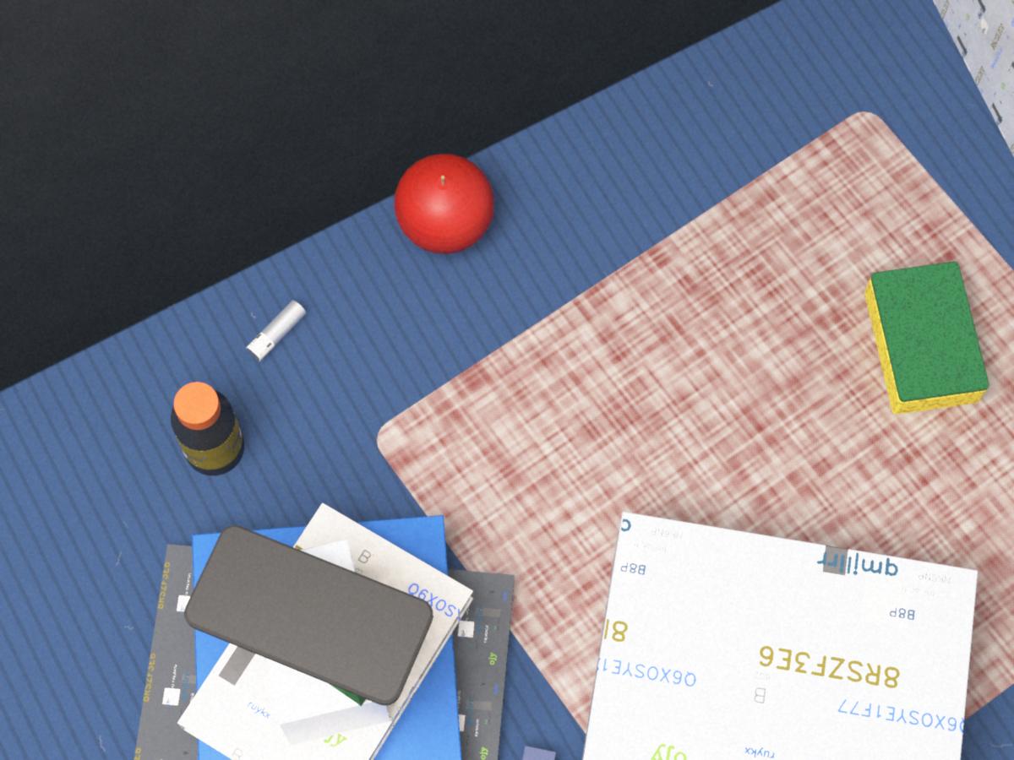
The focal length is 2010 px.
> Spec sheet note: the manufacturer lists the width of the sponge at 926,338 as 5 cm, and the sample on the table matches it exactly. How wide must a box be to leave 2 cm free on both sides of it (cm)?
That comes to 9 cm.
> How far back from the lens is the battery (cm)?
Depth: 105 cm.
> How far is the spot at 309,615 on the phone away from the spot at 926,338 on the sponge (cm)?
Straight line: 37 cm.
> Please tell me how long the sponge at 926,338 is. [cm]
It's 8 cm long.
